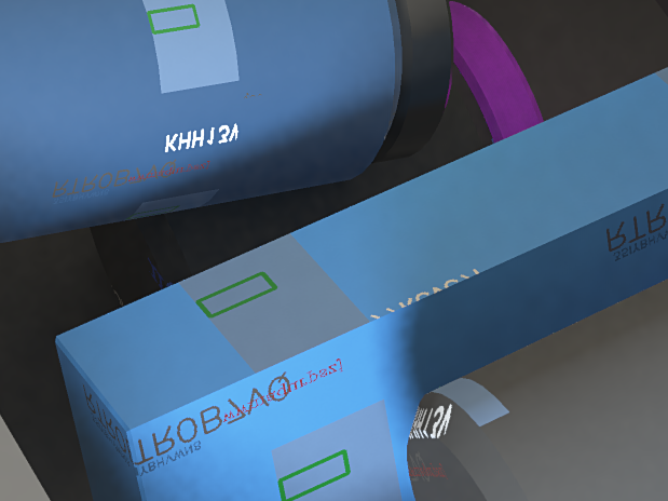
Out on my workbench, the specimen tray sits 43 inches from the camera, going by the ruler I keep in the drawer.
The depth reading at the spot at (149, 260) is 42.3 inches.
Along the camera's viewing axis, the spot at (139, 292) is 43.2 inches out.
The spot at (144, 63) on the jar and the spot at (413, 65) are 3 inches apart.
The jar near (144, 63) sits 38.7 inches from the camera.
